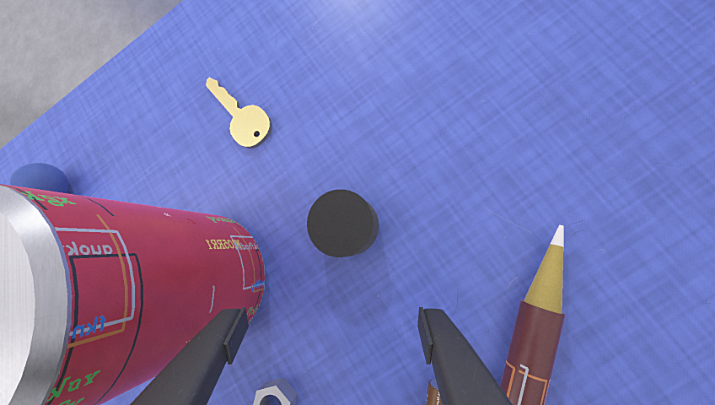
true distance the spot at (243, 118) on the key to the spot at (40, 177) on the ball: 13.1 centimetres
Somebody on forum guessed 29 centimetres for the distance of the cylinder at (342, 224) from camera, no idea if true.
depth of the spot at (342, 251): 14.9 centimetres
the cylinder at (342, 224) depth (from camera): 15.1 centimetres
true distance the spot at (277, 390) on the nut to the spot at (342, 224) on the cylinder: 9.2 centimetres
